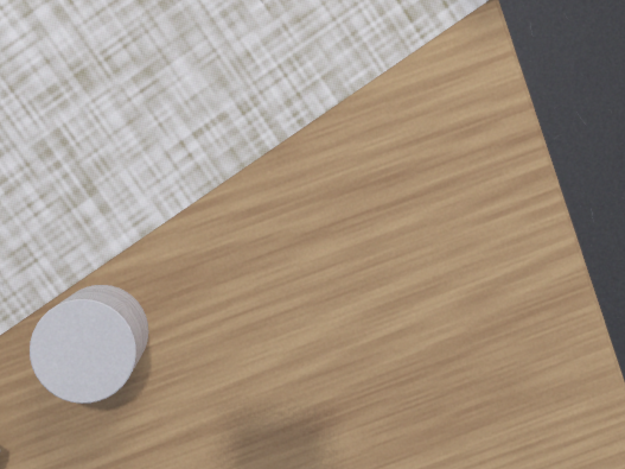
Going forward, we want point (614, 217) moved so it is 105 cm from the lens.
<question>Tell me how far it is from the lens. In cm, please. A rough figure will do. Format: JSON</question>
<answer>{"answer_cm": 118}</answer>
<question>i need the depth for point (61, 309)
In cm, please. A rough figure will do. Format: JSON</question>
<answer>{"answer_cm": 25}</answer>
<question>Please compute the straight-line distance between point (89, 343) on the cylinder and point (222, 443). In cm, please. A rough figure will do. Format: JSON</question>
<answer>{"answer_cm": 7}</answer>
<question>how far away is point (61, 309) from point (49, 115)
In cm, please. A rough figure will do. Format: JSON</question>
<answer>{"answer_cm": 7}</answer>
